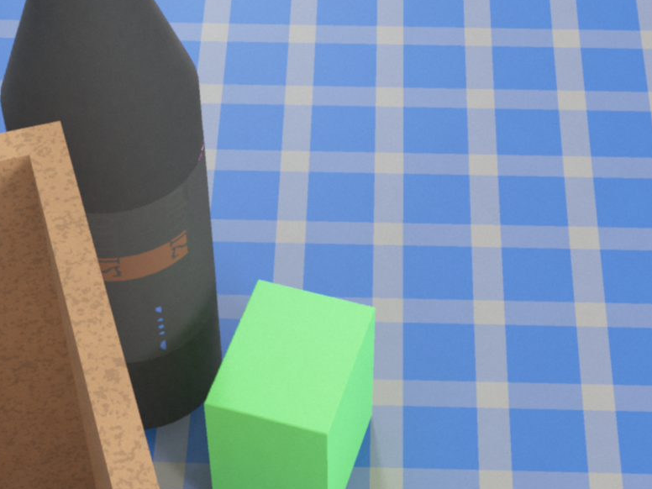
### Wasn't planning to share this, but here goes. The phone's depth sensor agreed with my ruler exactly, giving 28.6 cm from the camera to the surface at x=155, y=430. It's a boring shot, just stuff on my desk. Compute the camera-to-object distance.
28.6 cm

